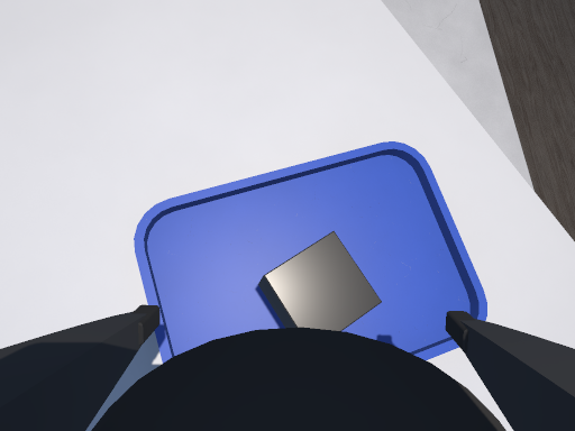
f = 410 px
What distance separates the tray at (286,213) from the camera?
9.3in.
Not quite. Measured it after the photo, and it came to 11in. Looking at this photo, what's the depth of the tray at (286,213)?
11in.
